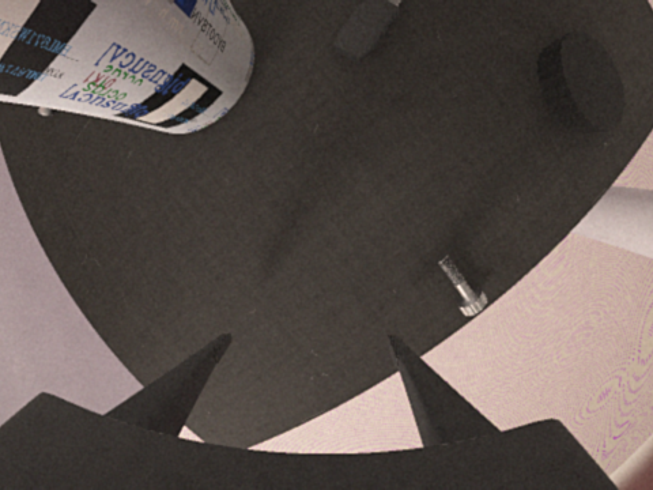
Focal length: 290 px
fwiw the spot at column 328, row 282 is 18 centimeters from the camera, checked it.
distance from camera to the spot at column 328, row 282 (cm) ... 18
